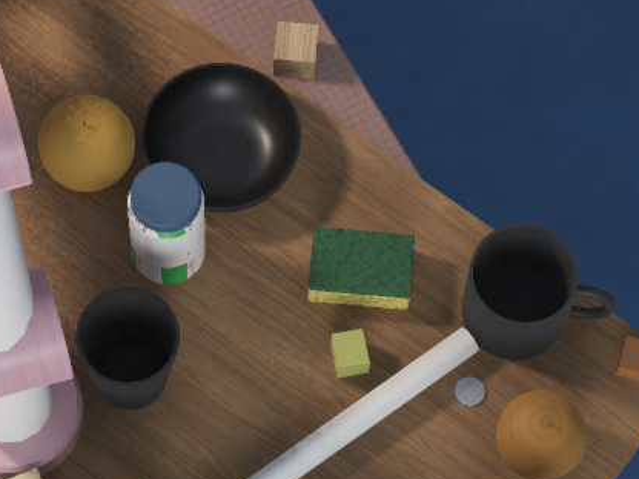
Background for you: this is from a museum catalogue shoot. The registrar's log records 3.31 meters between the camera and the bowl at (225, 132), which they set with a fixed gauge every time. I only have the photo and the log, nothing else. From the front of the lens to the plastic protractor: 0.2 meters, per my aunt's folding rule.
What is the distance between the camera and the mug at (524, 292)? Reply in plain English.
3.26 meters.
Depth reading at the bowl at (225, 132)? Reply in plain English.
That's given as 3.31 meters.
